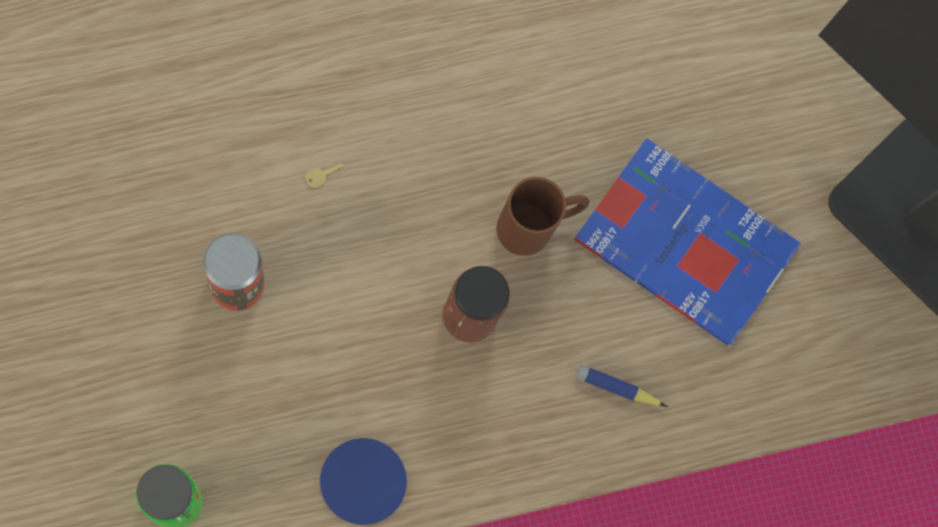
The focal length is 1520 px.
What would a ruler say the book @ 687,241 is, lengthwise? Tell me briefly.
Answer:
Along its longest axis, the book @ 687,241 measures 22 centimeters.
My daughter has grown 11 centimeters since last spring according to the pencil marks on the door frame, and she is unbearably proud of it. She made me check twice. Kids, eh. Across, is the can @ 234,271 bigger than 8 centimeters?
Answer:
No.
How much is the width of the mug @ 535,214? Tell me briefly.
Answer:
In reality, the mug @ 535,214 is 9 centimeters wide.
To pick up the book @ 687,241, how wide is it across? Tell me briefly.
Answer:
The physical width of the book @ 687,241 comes out to 15 centimeters.
